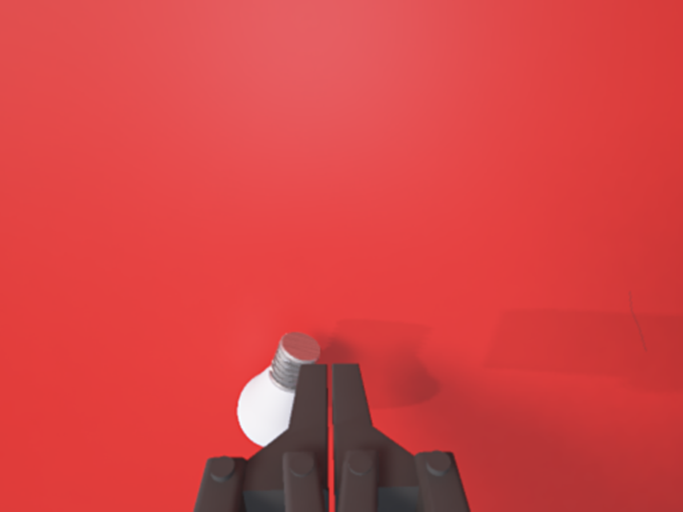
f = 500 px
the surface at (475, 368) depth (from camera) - 15.9 cm
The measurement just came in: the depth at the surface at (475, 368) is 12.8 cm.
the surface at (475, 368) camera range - 12.8 cm
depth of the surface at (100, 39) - 8.4 cm
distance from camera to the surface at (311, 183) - 10 cm
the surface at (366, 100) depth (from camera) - 9.1 cm
